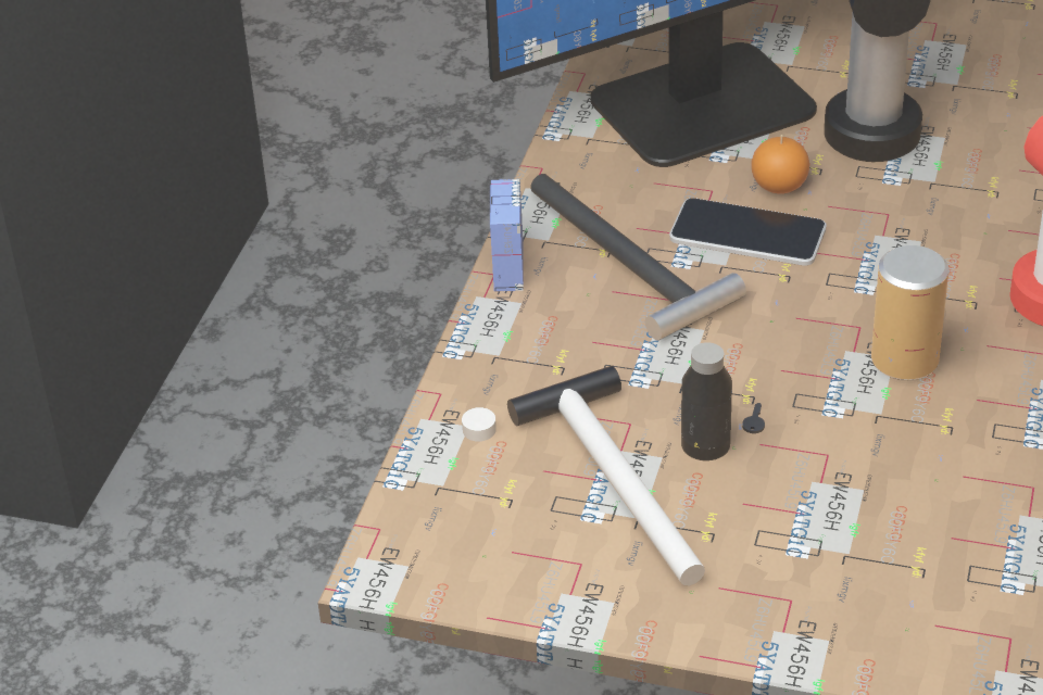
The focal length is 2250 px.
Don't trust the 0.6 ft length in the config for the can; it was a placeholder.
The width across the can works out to 0.2 ft.
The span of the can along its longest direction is 0.4 ft.
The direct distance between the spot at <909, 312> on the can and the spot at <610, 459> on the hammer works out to 1.1 ft.
